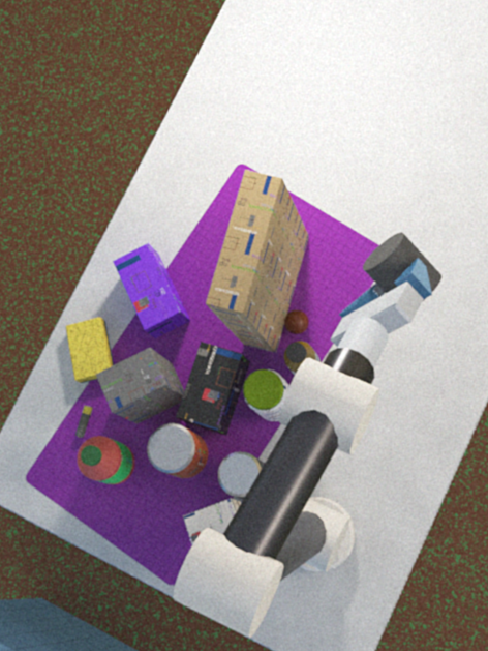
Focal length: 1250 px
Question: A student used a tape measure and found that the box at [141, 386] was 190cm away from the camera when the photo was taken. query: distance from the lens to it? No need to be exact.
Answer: Seen from the camera, the box at [141, 386] lies at a depth of 190cm.

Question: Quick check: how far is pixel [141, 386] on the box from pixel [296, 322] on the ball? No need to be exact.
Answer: The direct distance between pixel [141, 386] on the box and pixel [296, 322] on the ball works out to 27cm.

